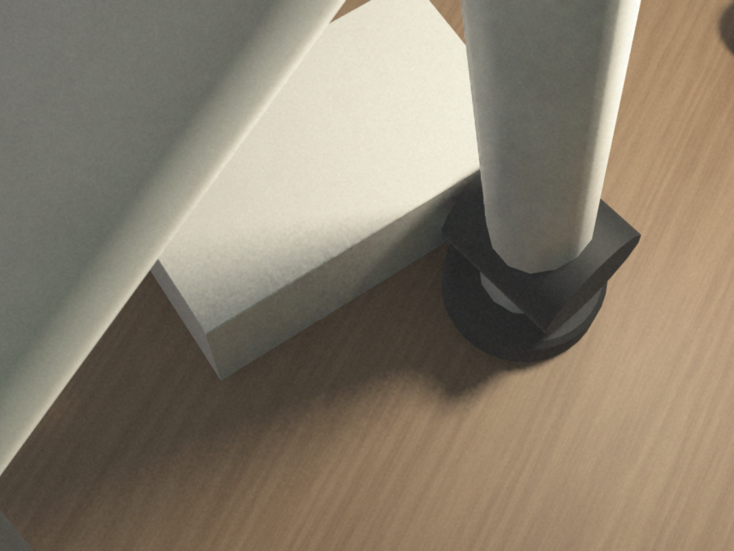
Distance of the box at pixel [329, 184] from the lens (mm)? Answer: 746
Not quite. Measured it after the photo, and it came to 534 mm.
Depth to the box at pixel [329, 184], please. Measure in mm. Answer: 534
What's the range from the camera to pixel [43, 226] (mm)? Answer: 150
